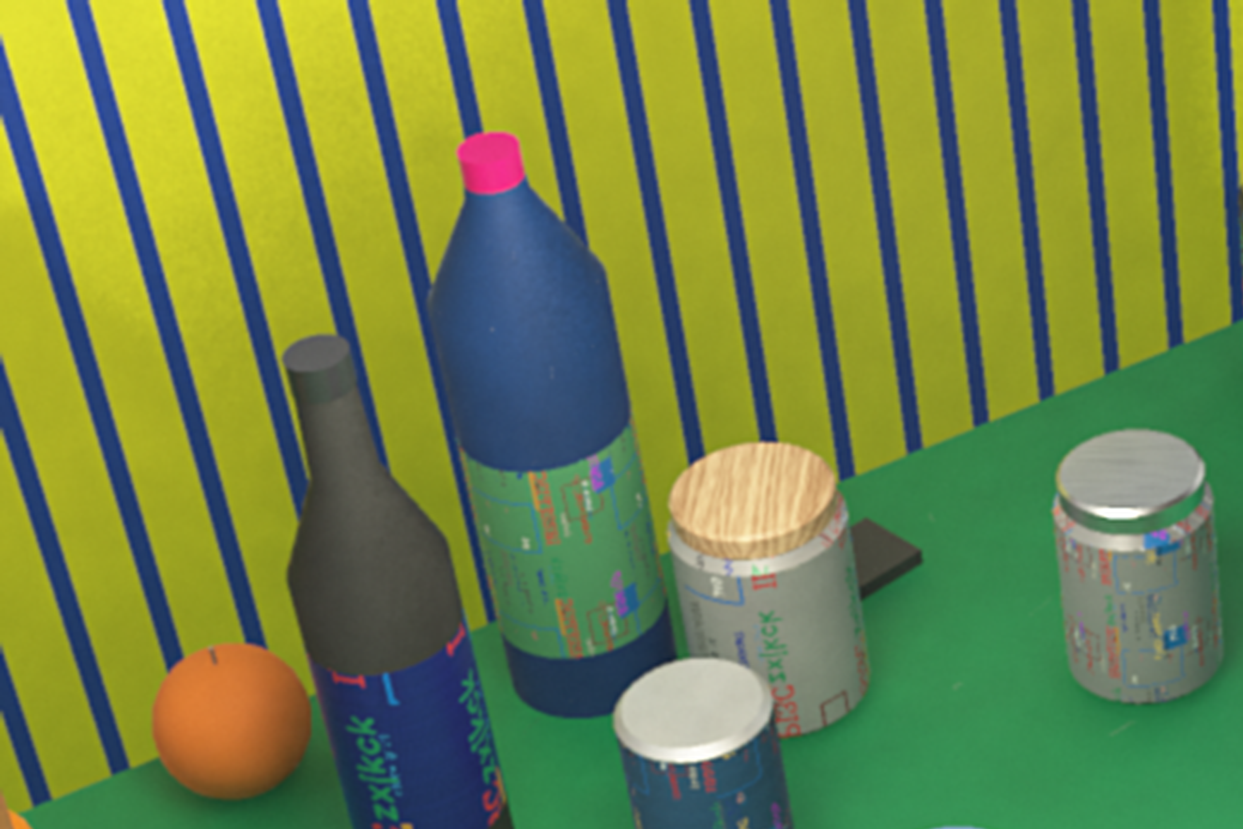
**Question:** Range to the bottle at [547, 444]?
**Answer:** 5.5ft

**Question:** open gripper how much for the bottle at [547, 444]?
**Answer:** 0.3ft

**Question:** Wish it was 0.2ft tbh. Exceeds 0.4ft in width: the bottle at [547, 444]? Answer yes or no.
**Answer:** no

